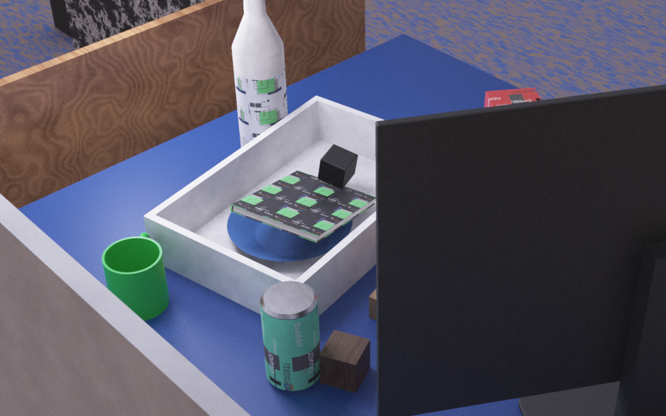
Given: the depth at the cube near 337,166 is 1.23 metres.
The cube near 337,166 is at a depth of 1.23 metres.
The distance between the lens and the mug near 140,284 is 1.09 metres.
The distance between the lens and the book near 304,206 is 1.18 metres.
